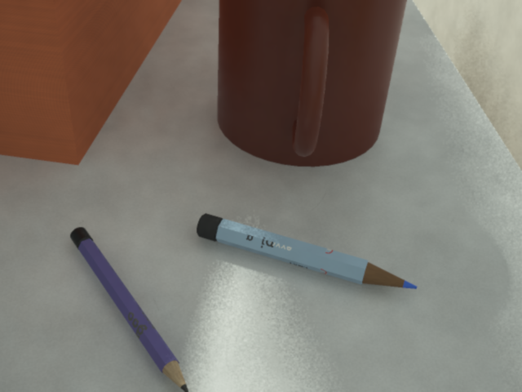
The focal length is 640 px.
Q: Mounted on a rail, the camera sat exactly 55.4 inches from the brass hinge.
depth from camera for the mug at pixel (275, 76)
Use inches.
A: 11.5 inches
